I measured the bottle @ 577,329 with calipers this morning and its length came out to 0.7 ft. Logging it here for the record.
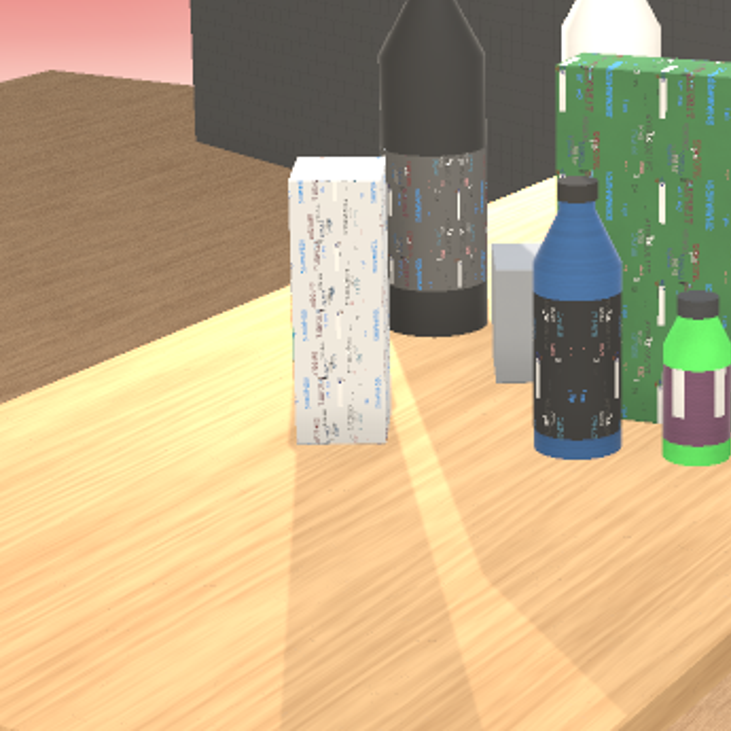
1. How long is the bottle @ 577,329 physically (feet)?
The answer is 0.7 ft.
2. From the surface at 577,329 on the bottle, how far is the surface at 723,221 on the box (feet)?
0.5 ft
